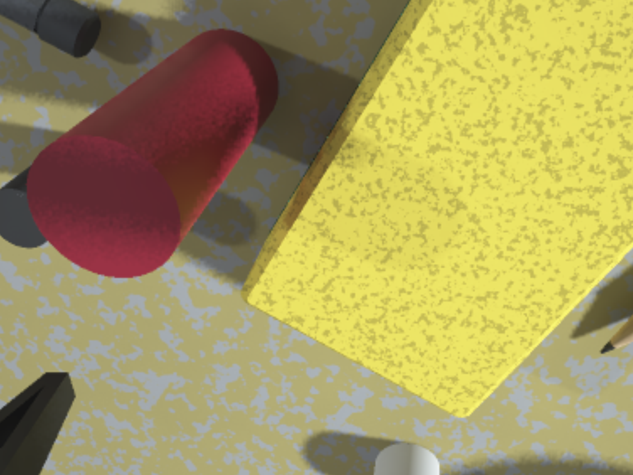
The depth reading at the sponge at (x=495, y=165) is 0.128 metres.
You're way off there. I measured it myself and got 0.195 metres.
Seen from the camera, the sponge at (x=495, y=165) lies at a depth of 0.195 metres.
